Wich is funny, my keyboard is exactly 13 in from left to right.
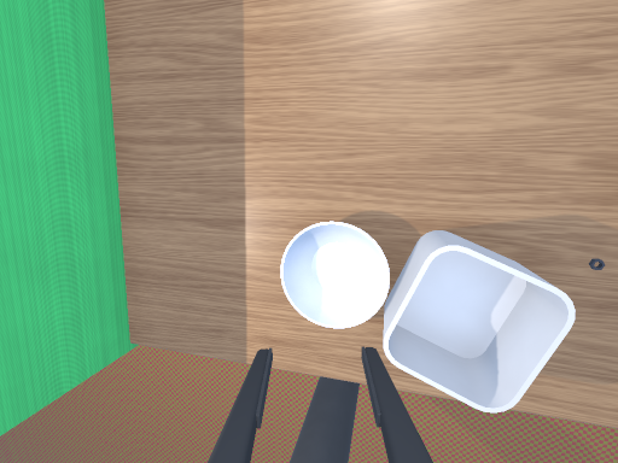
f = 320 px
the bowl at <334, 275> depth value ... 14.4 in
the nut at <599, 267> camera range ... 11.9 in
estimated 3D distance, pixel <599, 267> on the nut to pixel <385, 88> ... 10.6 in
